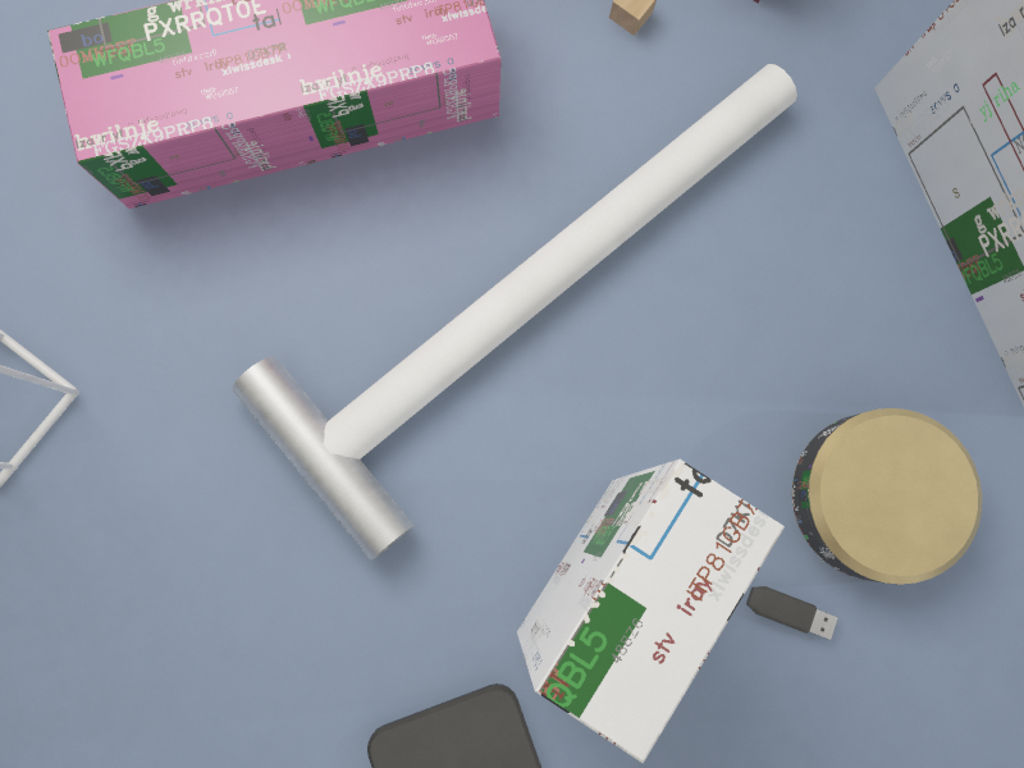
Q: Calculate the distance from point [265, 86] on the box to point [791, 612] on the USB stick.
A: Close to 360 mm.
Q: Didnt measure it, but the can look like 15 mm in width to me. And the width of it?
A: Approximately 88 mm.
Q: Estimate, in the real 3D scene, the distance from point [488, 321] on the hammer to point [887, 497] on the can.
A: Around 211 mm.
